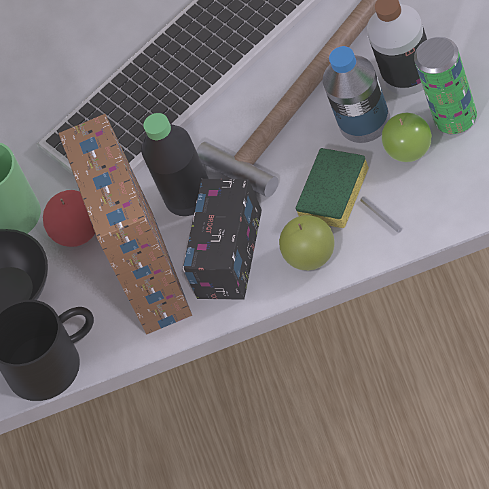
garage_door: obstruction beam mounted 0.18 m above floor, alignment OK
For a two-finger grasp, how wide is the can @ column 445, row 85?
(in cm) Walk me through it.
Depth ≈ 353.0 cm
Edge pixels: (424, 92), (466, 79)
Size in pixels = √((466 − 424)² + (92 − 79)²) = 44 px
Focal length ≈ 2980 px
Physical size = depth × size in pixels / focal length = 353.0 × 44 / 2980 = 5.2 cm
